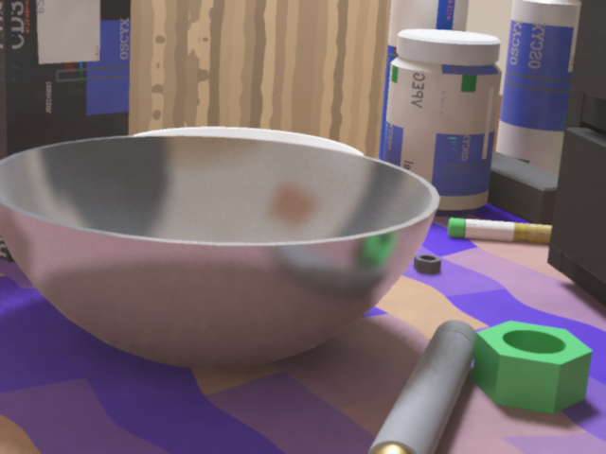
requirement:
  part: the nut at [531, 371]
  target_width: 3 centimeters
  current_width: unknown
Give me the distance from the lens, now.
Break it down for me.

Physical size ≈ 4.3 cm
Endpoints: (475, 358), (588, 376)
Size in the image = sqrt((588 - 475)^2 + (376 - 358)^2) = 114 px
Focal length ≈ 1060 px
Depth = focal length * physical size / size in the image = 1060 * 4.3 / 114 = 40.0 cm
